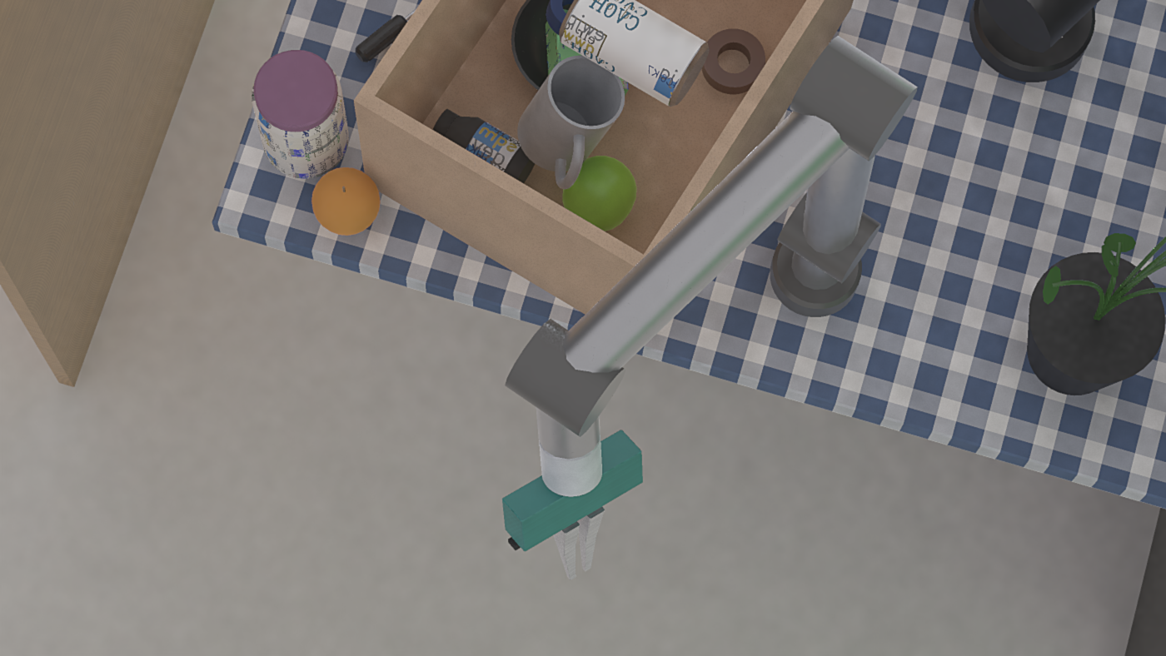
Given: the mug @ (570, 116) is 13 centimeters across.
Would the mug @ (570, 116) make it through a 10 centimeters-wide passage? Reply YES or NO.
NO
